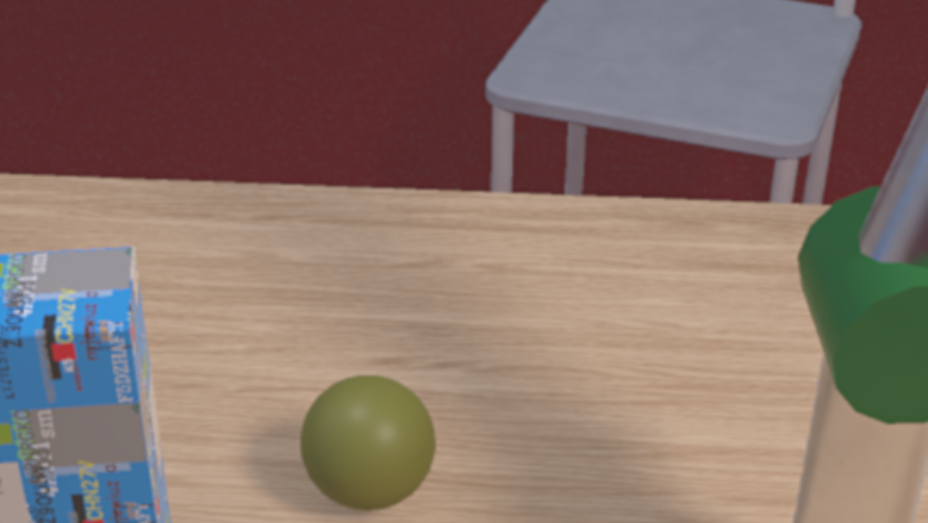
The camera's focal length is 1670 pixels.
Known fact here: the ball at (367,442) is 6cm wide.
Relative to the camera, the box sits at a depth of 65.5cm.
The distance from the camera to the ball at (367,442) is 73.7cm.
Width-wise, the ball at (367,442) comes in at 6cm.
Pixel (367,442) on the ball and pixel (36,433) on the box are 15cm apart.
